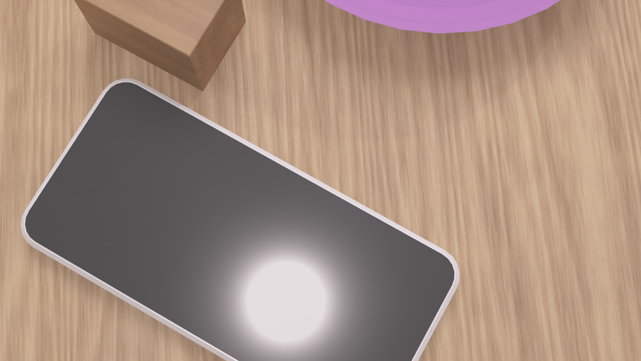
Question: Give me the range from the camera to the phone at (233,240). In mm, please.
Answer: ~315 millimetres

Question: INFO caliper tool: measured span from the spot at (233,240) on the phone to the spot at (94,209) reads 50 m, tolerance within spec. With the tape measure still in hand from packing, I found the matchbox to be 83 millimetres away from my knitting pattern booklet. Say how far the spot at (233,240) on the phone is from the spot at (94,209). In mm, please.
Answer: I think there's been a mix-up: it looks like 50 millimetres, not 50 m.

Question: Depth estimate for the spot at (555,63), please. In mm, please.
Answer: ~339 millimetres

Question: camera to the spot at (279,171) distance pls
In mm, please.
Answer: ~321 millimetres

